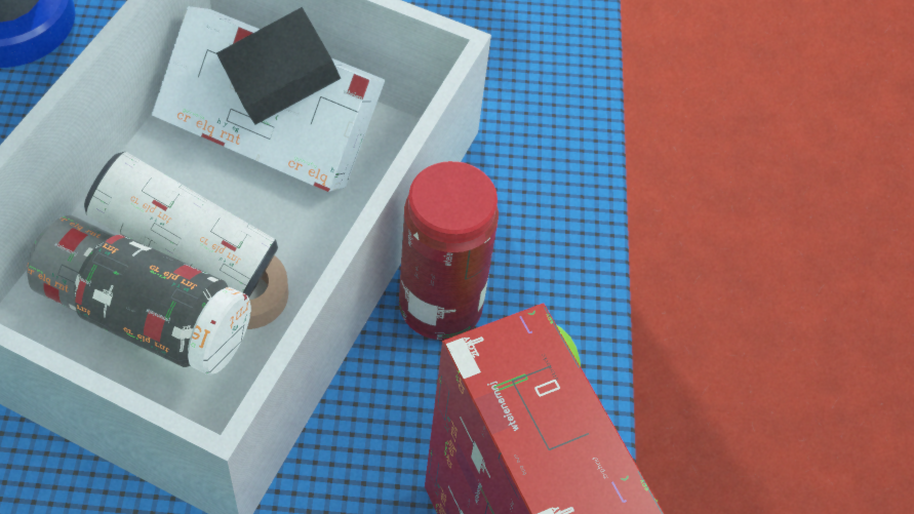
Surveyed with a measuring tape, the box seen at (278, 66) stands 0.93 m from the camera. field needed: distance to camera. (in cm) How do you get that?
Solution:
Depth = 93.0 cm, as given
Answer: 93.0 cm
